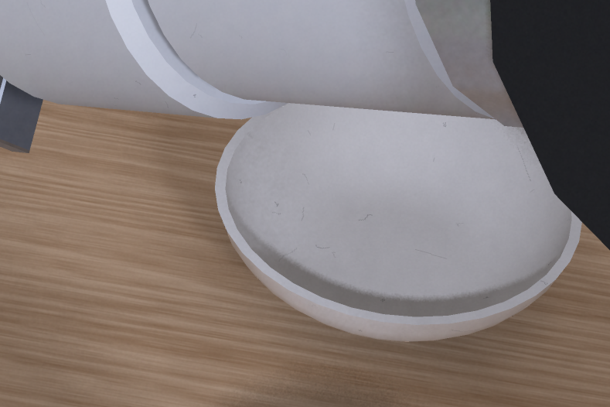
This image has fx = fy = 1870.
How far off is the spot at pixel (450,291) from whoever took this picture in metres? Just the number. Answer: 0.541
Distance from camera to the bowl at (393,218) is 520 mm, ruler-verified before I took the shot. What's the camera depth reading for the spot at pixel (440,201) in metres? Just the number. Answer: 0.526
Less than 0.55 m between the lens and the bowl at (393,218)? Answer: yes
